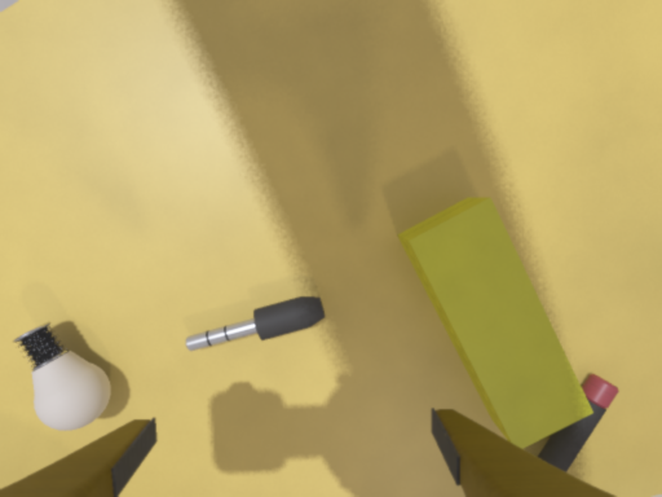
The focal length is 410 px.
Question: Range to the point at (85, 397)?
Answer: 15.5 centimetres

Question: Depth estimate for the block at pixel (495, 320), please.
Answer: 15.3 centimetres

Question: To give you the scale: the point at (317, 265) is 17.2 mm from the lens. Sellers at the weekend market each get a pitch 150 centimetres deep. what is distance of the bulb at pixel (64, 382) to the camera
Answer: 15.3 centimetres

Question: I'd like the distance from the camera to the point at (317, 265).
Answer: 17.2 mm can't be right. It looks like about 17.2 centimetres.

